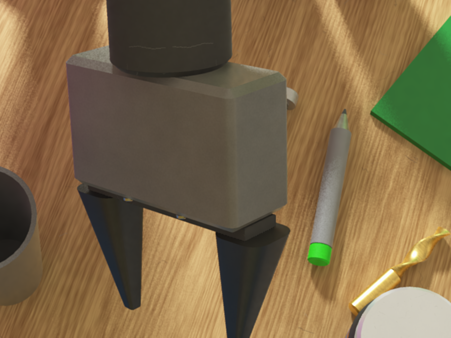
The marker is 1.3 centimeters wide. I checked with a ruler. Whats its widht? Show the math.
Real span ≈ 1.3 cm (your figure)
So the width is 1.3 cm.
